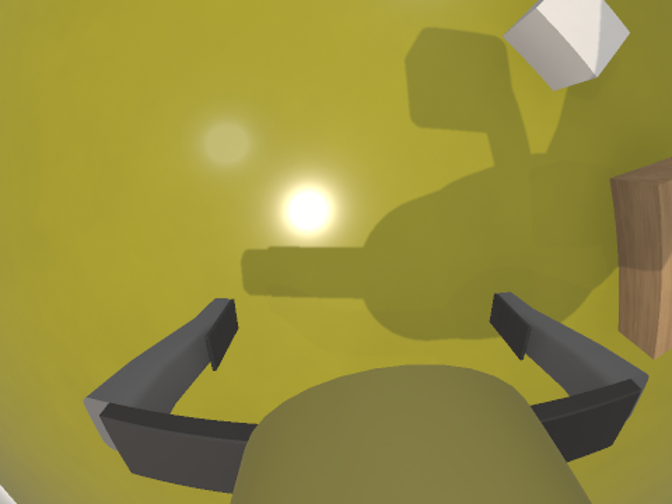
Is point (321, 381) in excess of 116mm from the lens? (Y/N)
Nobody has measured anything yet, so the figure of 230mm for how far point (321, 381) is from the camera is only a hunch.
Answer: Y
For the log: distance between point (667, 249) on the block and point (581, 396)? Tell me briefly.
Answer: 110mm
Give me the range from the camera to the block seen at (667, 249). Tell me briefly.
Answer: 101mm, roughly.
